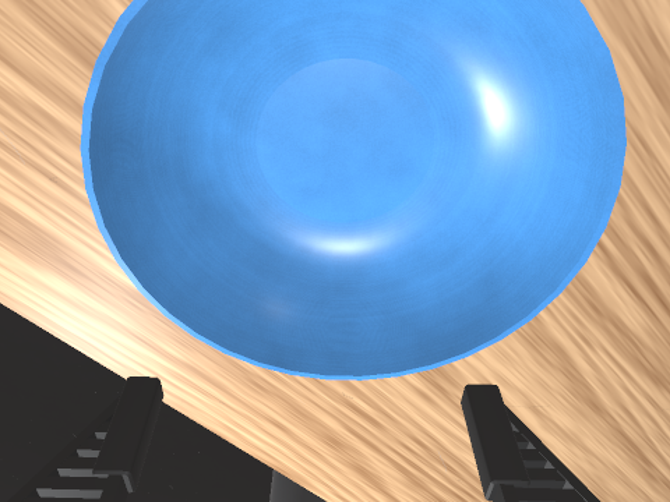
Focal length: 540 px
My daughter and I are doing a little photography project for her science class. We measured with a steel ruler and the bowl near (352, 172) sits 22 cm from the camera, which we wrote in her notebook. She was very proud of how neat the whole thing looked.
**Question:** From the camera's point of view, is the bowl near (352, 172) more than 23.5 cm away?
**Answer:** no

